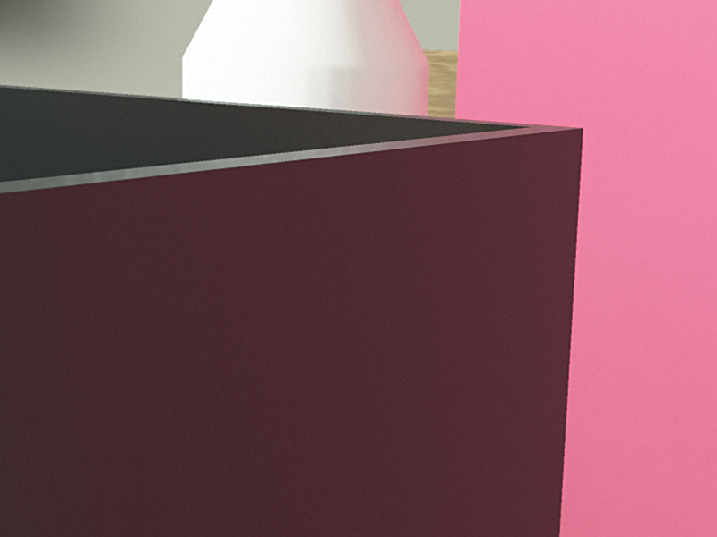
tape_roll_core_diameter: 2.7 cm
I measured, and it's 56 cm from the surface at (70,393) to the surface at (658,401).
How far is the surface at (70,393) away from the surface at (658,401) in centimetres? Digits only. 56
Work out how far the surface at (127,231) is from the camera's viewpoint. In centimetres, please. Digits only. 22.4
